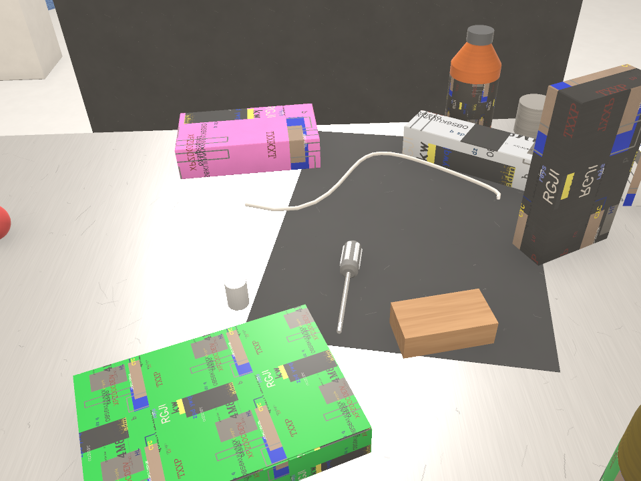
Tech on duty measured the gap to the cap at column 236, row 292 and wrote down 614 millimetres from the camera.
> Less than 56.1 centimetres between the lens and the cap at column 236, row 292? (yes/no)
no
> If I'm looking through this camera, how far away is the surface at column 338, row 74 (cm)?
128.3
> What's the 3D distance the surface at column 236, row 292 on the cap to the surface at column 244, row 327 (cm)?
5.8
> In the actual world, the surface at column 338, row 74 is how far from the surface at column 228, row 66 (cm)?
23.3
